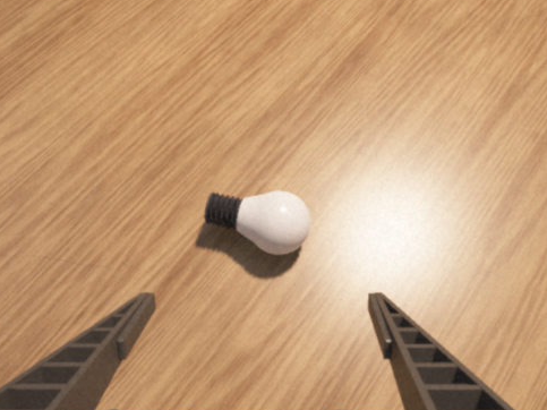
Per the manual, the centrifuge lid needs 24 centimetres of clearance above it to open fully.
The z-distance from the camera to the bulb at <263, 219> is 24 centimetres.
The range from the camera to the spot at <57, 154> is 29 centimetres.
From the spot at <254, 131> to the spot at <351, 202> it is 7 centimetres.
